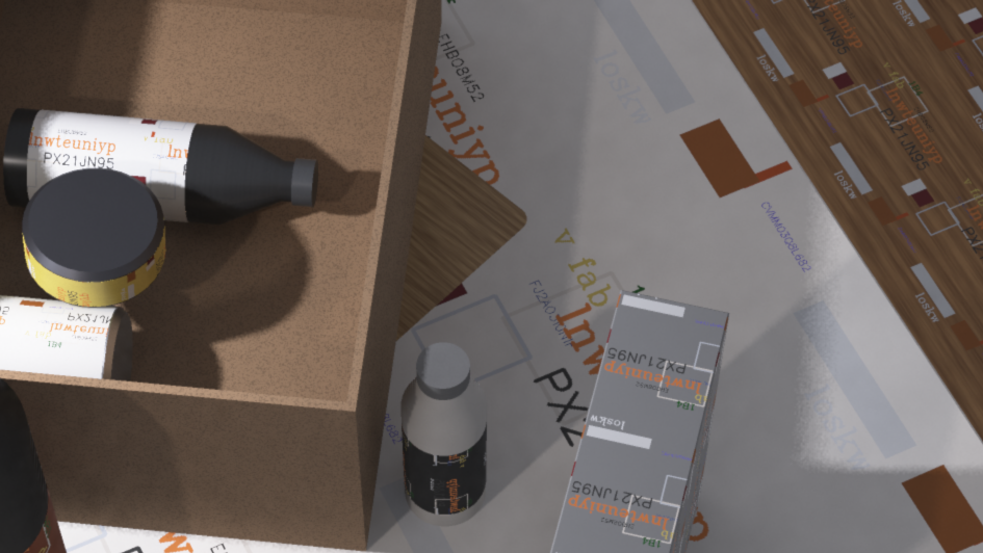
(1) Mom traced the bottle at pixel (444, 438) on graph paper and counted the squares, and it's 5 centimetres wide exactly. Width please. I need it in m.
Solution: 0.05 m
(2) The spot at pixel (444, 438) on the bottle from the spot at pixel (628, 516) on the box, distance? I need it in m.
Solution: About 0.18 m
